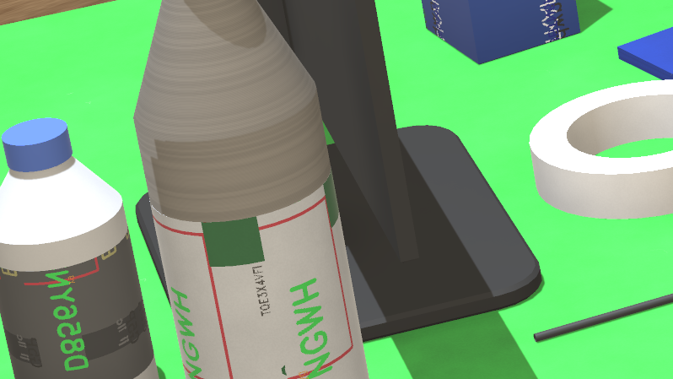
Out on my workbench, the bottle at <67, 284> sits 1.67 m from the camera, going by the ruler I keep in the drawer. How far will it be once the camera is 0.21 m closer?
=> 1.46 m.
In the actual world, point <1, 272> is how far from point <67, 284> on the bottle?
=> 0.03 m.
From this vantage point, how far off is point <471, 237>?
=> 1.79 m.
